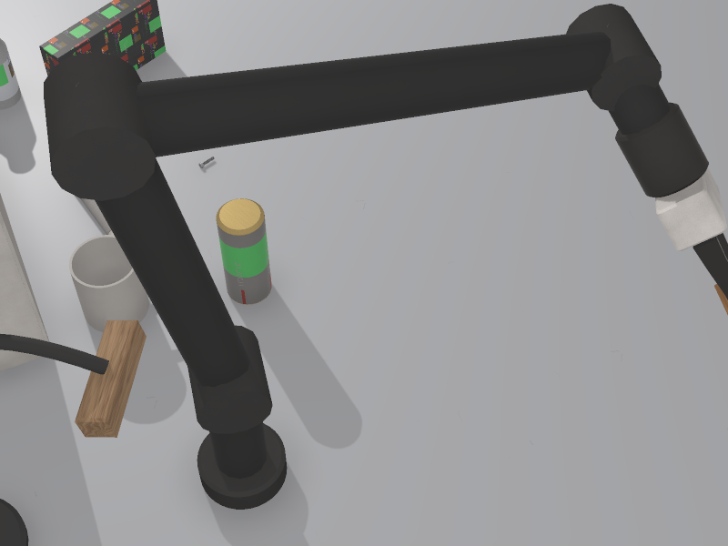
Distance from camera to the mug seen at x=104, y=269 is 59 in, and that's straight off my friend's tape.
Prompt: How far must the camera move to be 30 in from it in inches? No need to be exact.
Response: 29

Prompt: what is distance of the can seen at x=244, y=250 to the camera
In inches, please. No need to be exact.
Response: 56

